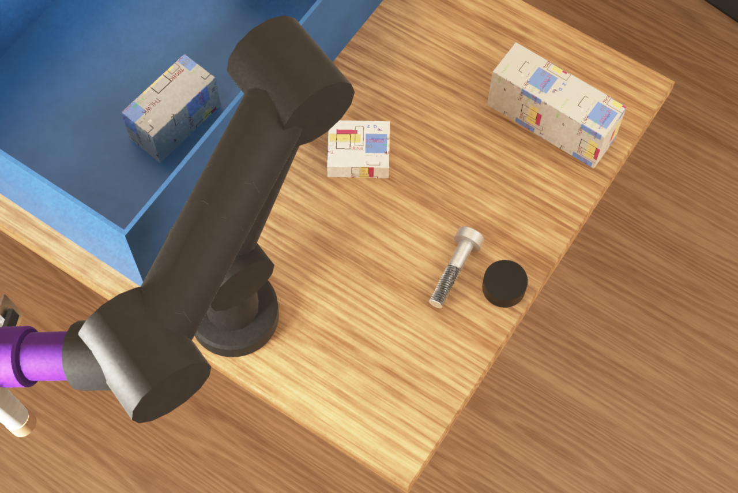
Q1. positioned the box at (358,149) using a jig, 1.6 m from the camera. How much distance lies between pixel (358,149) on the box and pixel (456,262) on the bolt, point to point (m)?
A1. 0.19 m

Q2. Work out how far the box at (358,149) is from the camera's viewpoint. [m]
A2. 1.6 m

